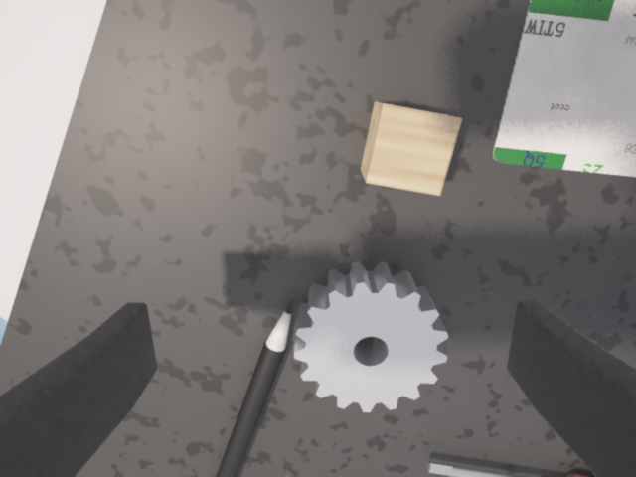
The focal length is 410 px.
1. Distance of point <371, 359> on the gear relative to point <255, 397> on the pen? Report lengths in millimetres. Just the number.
49
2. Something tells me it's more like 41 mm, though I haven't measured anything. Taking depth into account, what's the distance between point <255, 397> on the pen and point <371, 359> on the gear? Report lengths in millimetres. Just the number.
49
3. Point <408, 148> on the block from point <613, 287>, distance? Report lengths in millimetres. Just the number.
101
